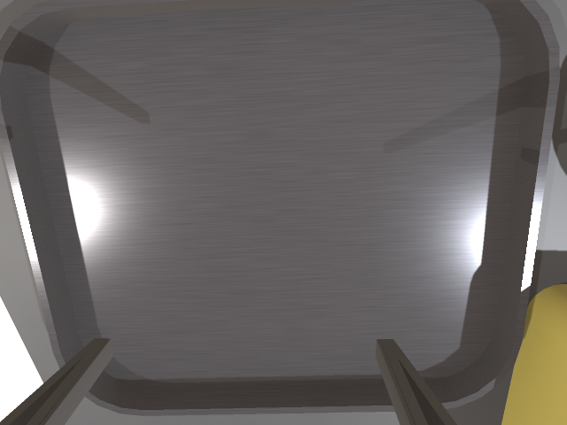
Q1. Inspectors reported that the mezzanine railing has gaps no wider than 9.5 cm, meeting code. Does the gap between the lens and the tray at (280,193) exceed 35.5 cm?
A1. nope

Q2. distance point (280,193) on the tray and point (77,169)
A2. 10.7 cm

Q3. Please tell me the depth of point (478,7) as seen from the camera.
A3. 16.7 cm

